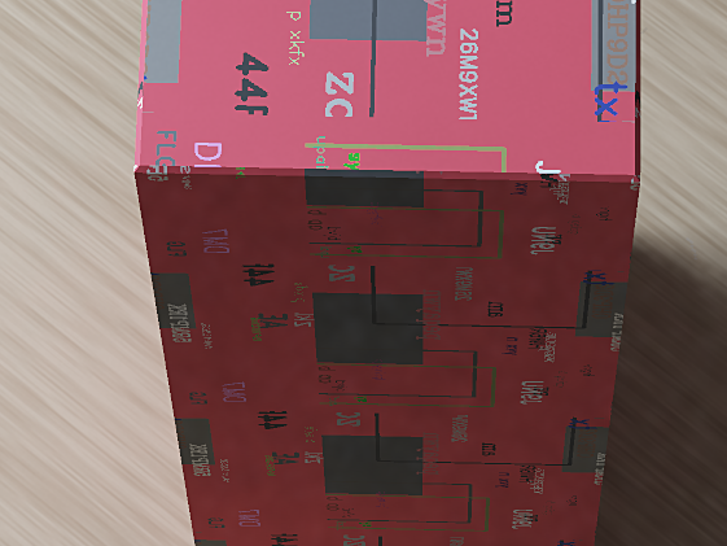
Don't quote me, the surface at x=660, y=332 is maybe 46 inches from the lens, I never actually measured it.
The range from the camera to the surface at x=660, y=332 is 31.8 inches.
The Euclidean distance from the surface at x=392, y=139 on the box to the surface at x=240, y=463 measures 5.3 inches.
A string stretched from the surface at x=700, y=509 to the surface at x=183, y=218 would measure 7.8 inches.
